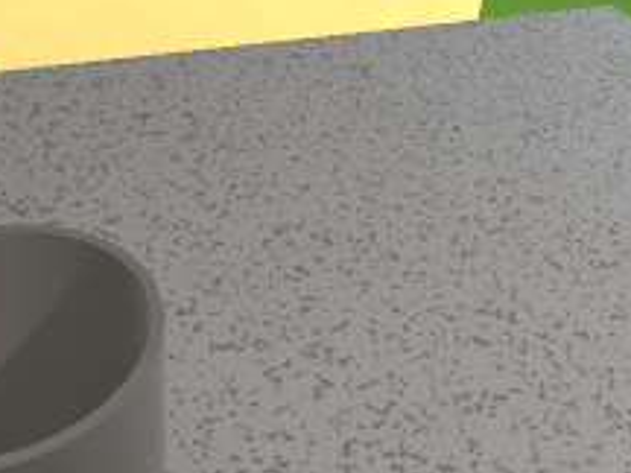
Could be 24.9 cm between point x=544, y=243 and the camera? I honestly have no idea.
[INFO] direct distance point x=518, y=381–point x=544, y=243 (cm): 10.2
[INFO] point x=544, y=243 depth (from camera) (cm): 36.2
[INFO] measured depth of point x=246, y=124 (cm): 42.8
